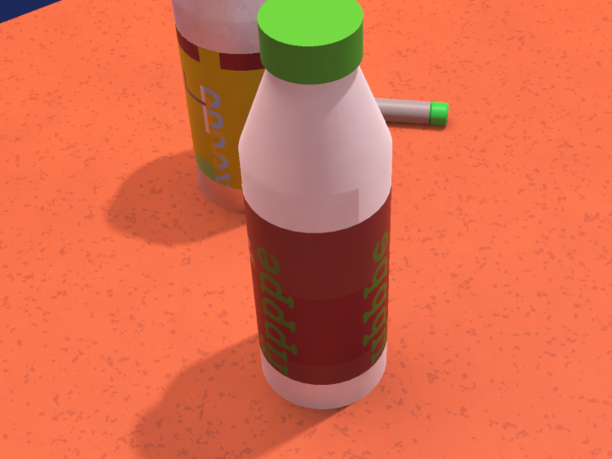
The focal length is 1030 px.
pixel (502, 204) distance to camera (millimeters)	458
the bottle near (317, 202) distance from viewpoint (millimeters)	309
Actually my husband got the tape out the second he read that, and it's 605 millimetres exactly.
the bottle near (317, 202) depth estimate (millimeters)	605
